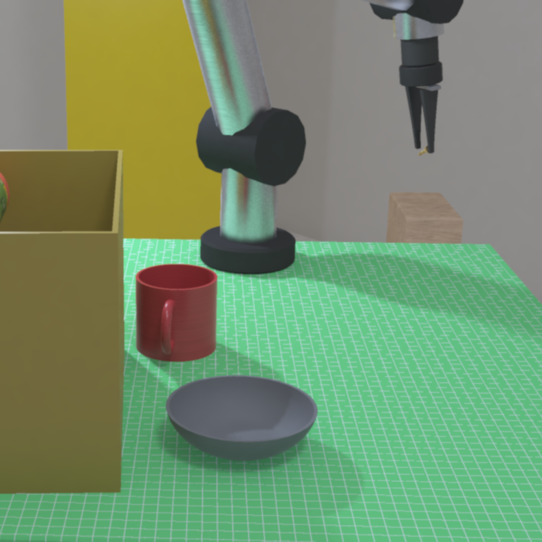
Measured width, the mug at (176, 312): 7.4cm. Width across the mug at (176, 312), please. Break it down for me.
True span ≈ 7.4 cm (your figure)
So the width is 7.4 cm.
